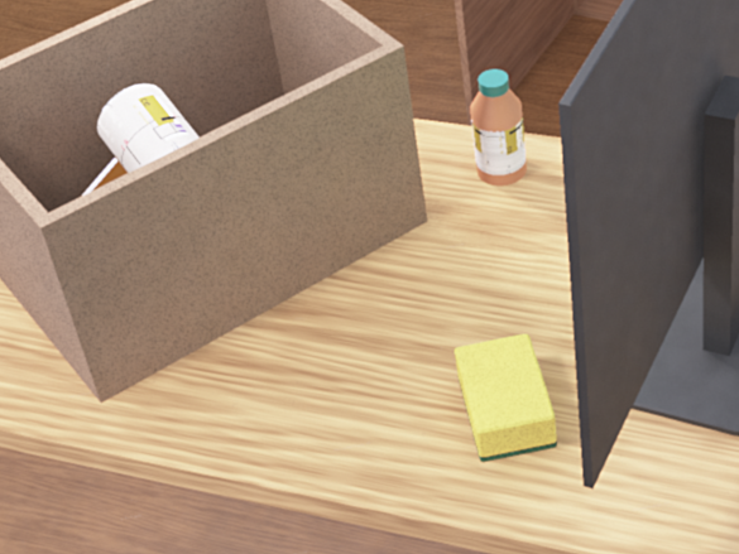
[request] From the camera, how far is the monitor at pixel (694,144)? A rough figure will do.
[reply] I'd say 1.3 meters.
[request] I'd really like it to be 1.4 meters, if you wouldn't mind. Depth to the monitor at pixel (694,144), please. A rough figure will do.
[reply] About 1.3 meters from the camera.
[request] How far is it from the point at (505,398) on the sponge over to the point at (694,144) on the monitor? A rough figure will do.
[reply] Somewhere around 0.3 meters.
